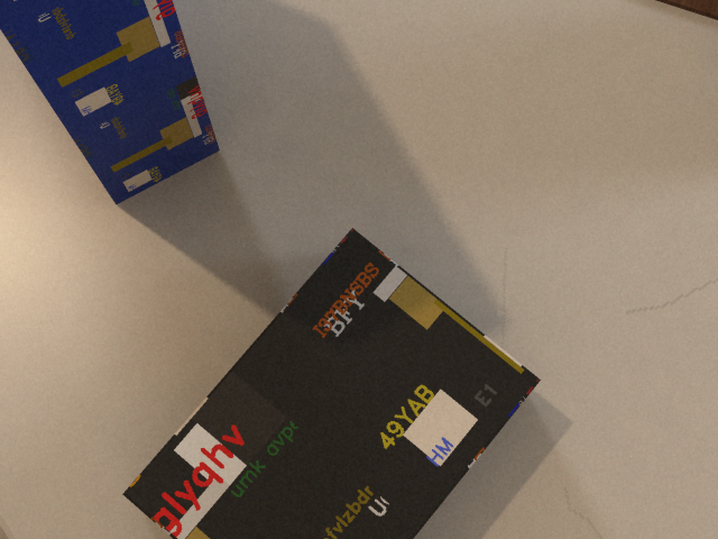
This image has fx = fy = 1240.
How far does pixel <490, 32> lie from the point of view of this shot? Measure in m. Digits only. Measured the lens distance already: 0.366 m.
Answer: 0.366
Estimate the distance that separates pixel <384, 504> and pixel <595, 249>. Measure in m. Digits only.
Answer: 0.098
